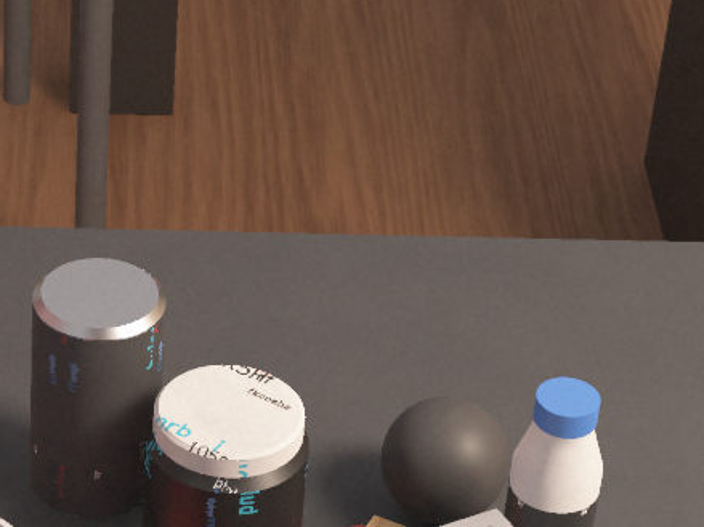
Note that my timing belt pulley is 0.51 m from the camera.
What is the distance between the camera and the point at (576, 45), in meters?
3.15 m.
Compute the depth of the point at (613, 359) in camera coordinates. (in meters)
1.61 m.
